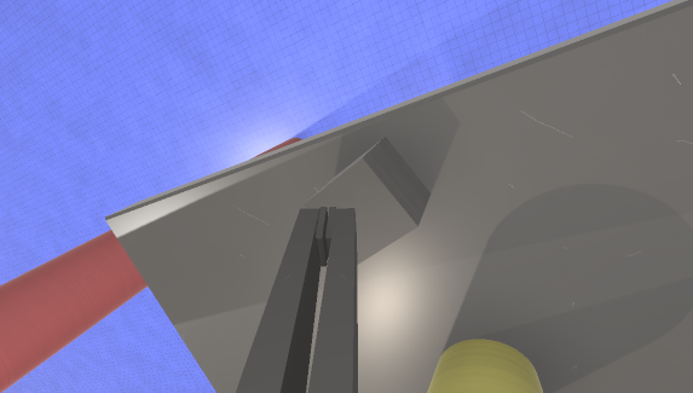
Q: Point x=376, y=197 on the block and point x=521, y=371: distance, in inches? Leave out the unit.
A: 4.5
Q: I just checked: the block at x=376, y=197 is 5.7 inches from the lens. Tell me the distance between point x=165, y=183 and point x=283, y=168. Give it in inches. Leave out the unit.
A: 42.8
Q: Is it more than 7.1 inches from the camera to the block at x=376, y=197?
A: no
